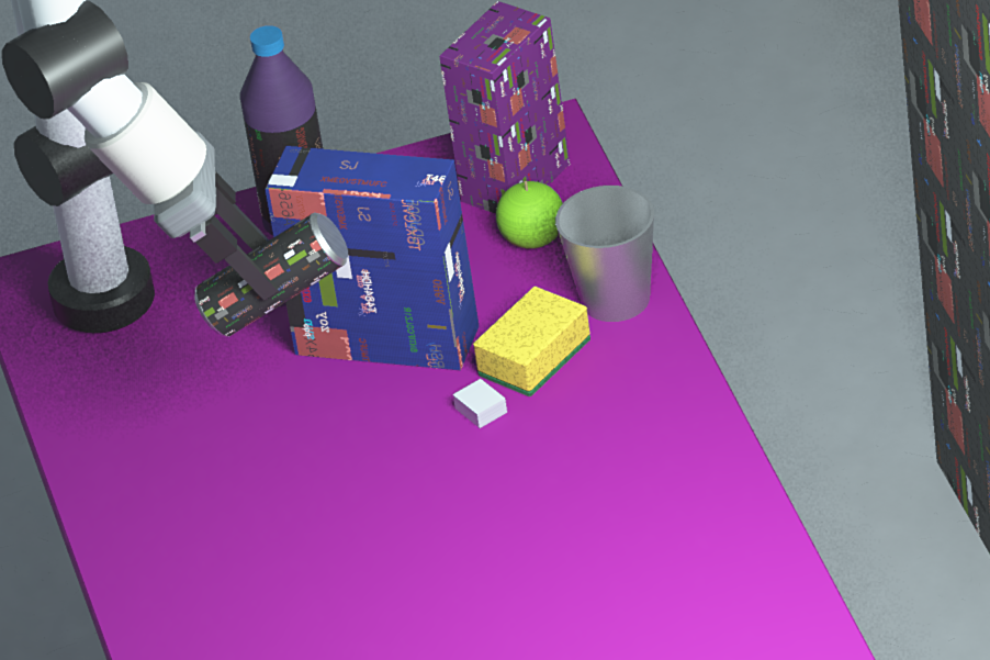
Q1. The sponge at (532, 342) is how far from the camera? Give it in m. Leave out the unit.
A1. 4.8

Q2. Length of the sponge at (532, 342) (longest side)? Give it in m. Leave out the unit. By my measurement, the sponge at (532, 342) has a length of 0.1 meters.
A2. 0.1

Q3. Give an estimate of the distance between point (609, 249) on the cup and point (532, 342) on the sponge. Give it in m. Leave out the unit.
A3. 0.1

